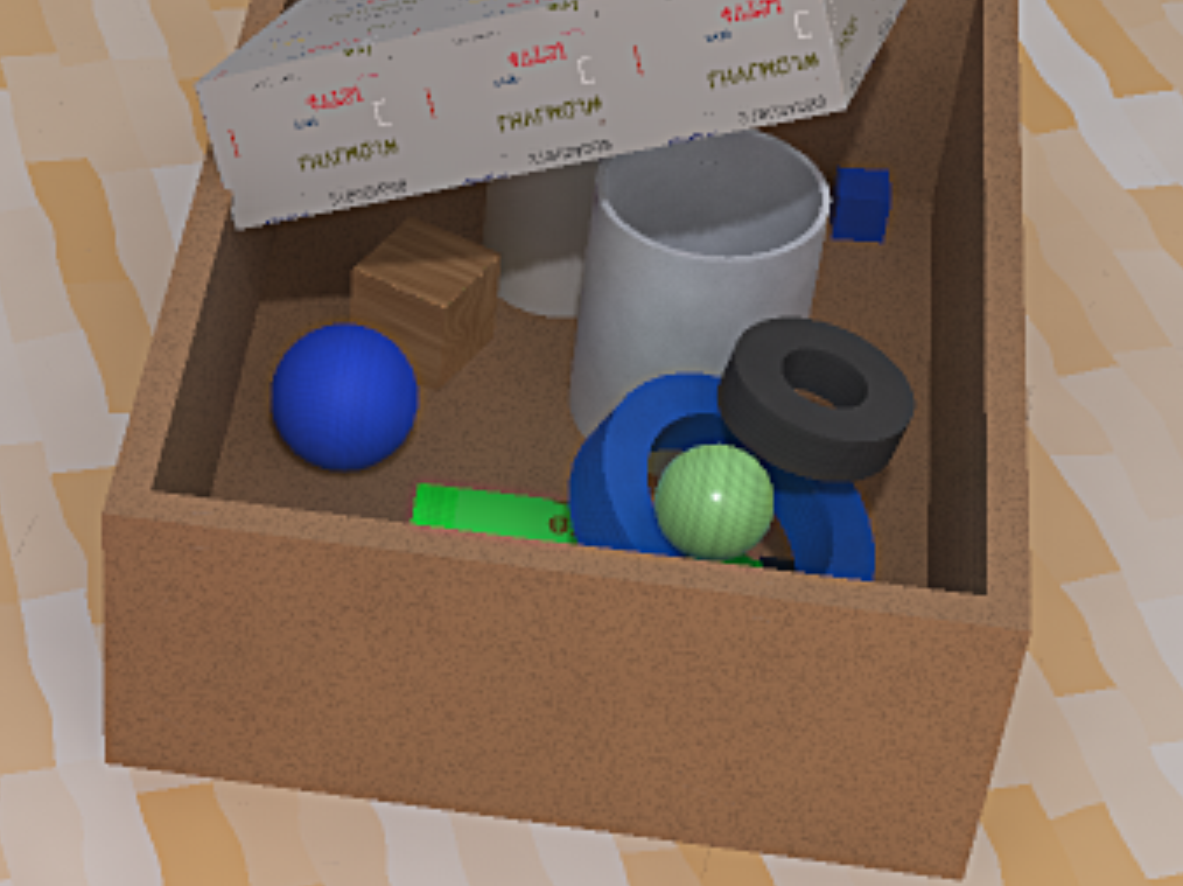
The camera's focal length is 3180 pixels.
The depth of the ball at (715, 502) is 105.7 centimetres.
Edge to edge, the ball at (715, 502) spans 3.8 centimetres.
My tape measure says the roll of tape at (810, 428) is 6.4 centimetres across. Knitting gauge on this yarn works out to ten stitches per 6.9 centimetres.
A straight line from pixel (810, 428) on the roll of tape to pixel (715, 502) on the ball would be 6 centimetres long.
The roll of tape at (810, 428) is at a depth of 107.6 centimetres.
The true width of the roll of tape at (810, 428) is 6.4 centimetres.
